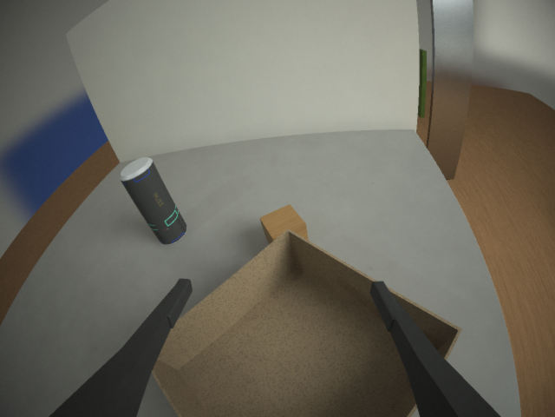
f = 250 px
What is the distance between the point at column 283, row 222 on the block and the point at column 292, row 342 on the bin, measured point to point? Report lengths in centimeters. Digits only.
13.8
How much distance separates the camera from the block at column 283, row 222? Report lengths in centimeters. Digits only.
30.1
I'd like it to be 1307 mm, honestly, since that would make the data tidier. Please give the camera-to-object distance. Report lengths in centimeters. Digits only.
30.1
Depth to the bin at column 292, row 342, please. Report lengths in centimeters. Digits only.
22.7
